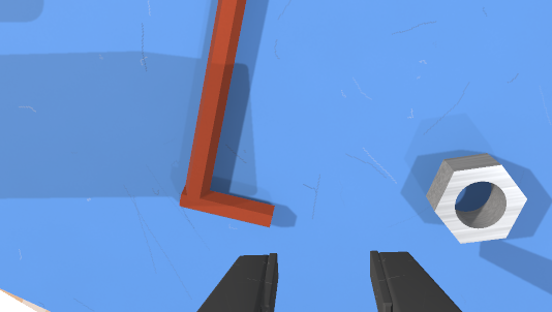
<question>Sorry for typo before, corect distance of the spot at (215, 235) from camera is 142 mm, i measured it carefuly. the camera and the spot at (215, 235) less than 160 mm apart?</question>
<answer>yep</answer>
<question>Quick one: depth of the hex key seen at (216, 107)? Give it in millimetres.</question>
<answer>123</answer>
